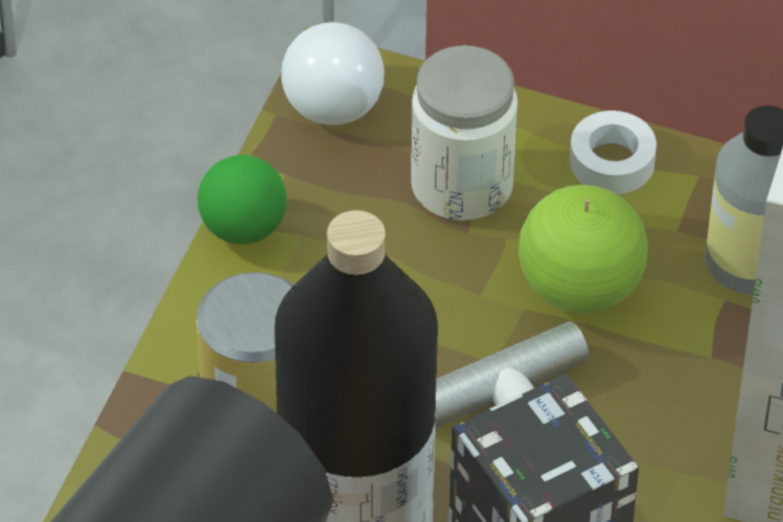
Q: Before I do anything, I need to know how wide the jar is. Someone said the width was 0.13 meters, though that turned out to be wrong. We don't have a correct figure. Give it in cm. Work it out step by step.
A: Distance from the camera ≈ 214.9 cm
Endpoints: (412, 131), (514, 133)
Size in pixels = sqrt((514 - 412)^2 + (133 - 131)^2) = 102 px
Focal length ≈ 3440 px
Real size = distance from the camera * size in pixels / focal length = 214.9 * 102 / 3440 = 6.4 cm
